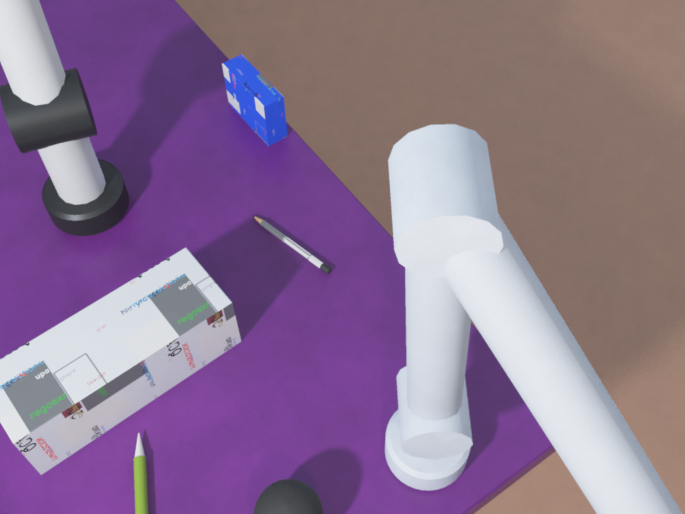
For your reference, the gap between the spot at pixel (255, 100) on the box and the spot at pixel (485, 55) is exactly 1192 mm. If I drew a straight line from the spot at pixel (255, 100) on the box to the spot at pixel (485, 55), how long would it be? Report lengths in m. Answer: 1.192 m
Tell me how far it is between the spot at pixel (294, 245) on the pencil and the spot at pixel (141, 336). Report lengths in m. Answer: 0.161 m
